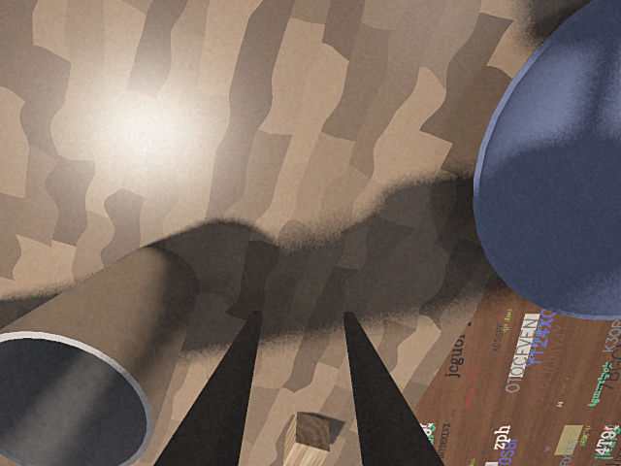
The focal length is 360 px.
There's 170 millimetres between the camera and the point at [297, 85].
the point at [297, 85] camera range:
170 millimetres
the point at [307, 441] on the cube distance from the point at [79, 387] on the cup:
135 millimetres
